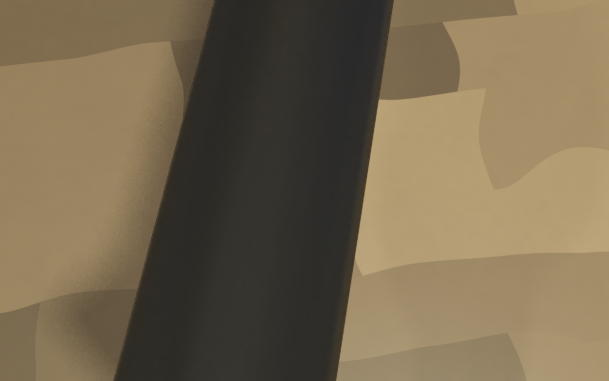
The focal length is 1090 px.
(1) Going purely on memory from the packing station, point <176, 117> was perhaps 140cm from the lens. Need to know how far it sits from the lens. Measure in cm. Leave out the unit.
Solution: 47.8
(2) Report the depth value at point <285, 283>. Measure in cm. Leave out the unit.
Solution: 19.1
